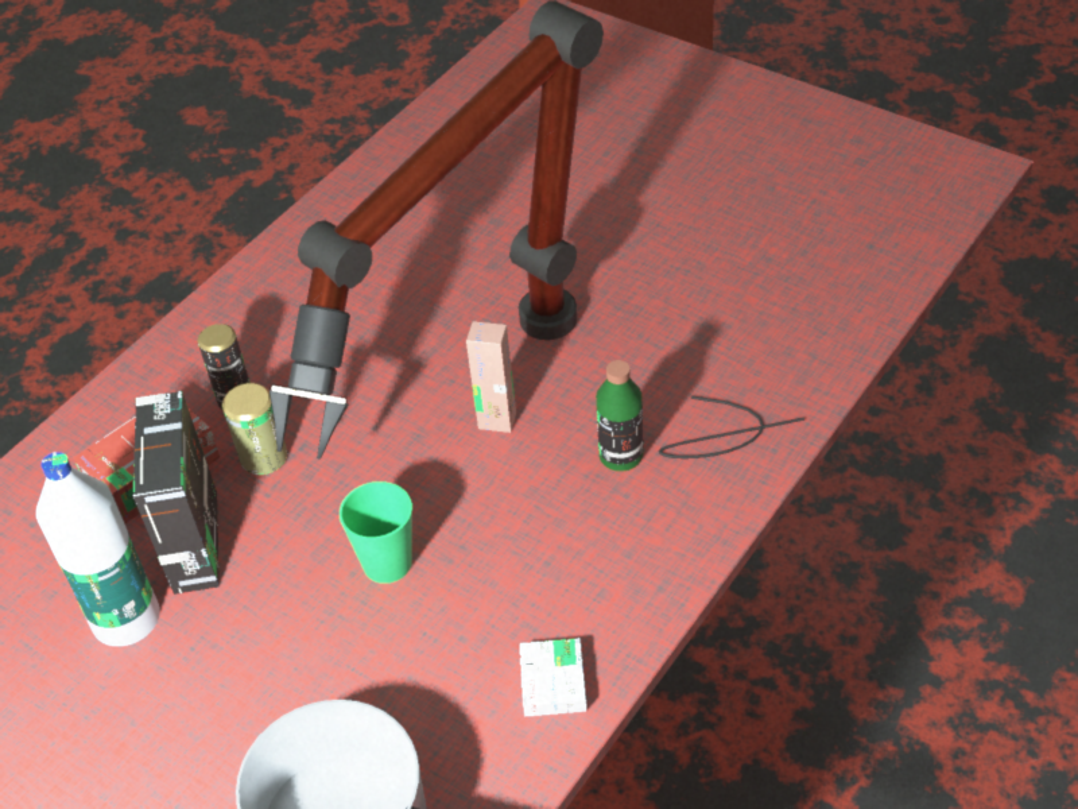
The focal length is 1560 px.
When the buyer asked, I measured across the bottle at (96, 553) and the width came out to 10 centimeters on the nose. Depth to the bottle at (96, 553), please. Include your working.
Physical size ~ 10.0 cm (given)
Endpoints: (59, 564), (127, 531)
Size in the image = sqrt((127 - 59)**2 + (564 - 531)**2) = 76 px
Depth = focal length * physical size / size in the image = 1560 * 10.0 / 76 = 205.3 cm
